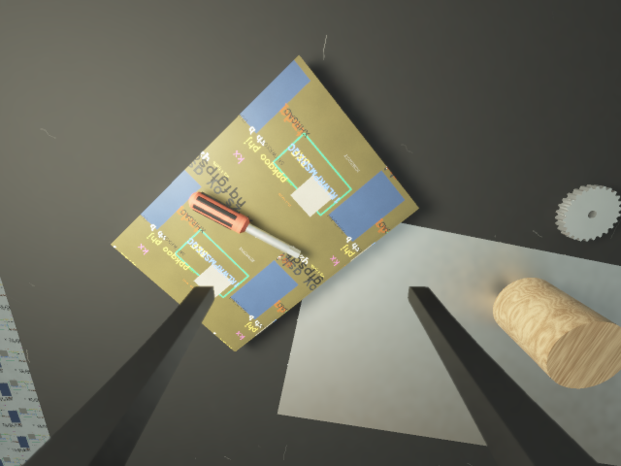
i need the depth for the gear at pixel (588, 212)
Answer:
24.5 cm
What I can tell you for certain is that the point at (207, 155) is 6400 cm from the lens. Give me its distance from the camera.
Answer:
Roughly 22.3 cm. The 6400 cm figure must have the wrong number or unit.
